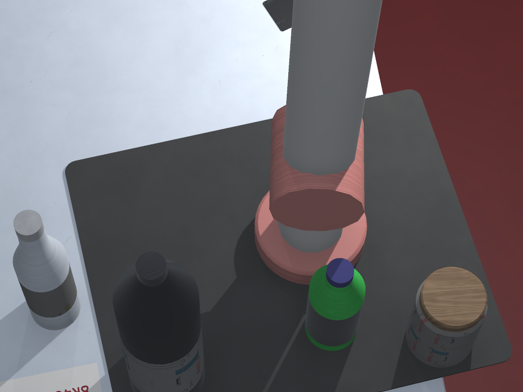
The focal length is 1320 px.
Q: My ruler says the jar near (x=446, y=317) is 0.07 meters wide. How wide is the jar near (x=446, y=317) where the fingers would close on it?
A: According to the information above, 0.07 meters.
